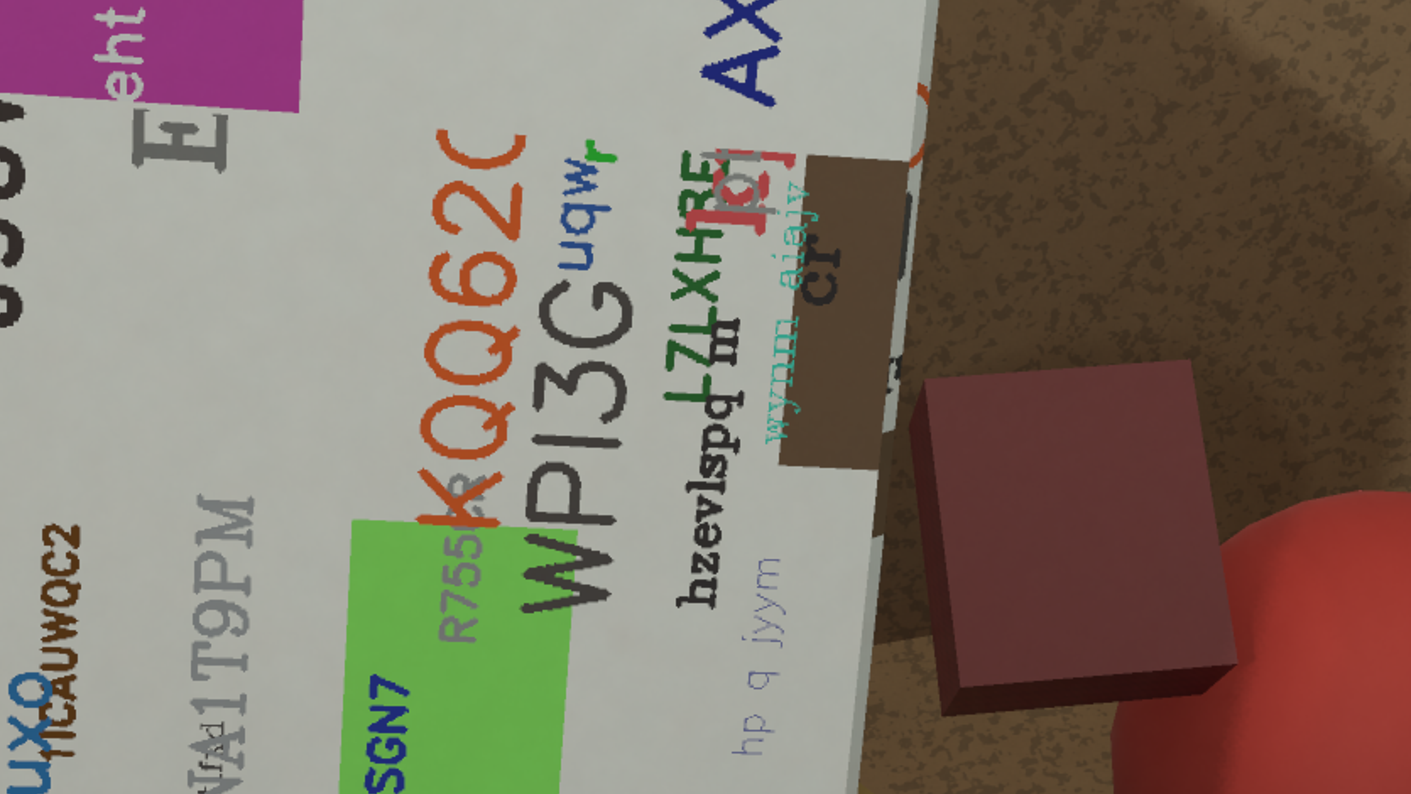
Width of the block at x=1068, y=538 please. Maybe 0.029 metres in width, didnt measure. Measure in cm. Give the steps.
Distance from the camera ≈ 27.9 cm
Endpoints: (923, 552), (1213, 519)
Size in pixels = sqrt((1213 - 923)^2 + (552 - 519)^2) = 292 px
Focal length ≈ 2430 px
True size = distance from the camera * size in pixels / focal length = 27.9 * 292 / 2430 = 3.4 cm
